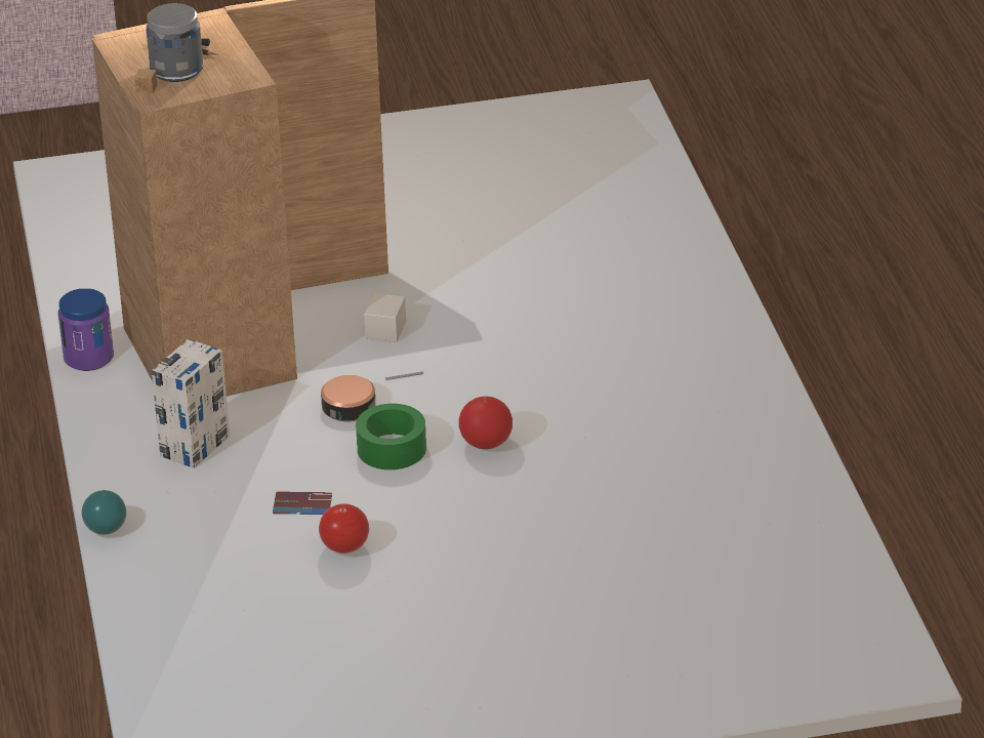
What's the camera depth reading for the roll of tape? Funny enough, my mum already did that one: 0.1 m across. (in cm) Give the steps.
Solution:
True size = 10.0 cm, as given
Opposite edges: (357, 437), (425, 437)
Size in the image = 425 − 357 = 68 px
Focal length ≈ 3210 px
Depth = focal length × true size / size in the image = 3210 × 10.0 / 68 = 472.1 cm
